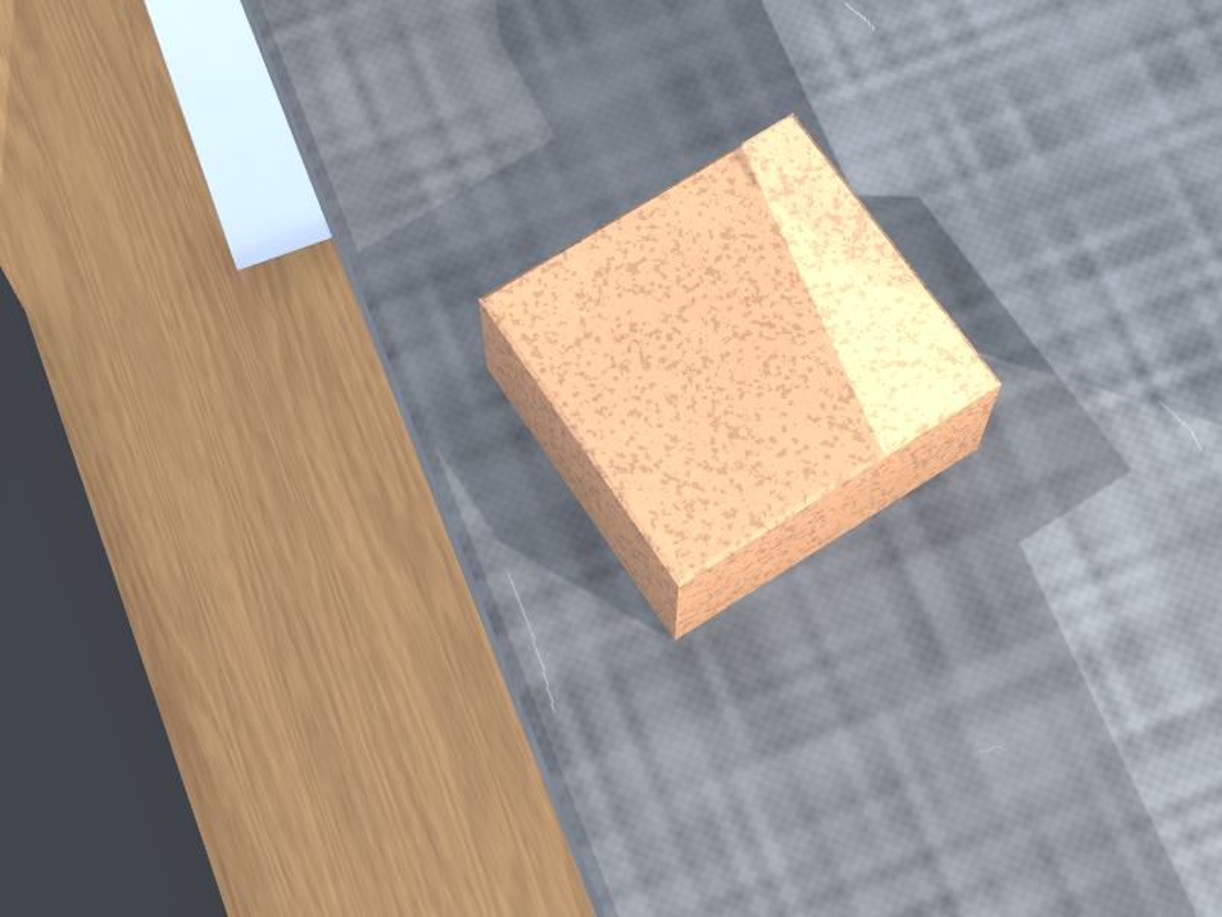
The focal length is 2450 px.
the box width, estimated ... 6.9 centimetres
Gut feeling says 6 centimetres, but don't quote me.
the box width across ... 6.9 centimetres
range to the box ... 40.4 centimetres
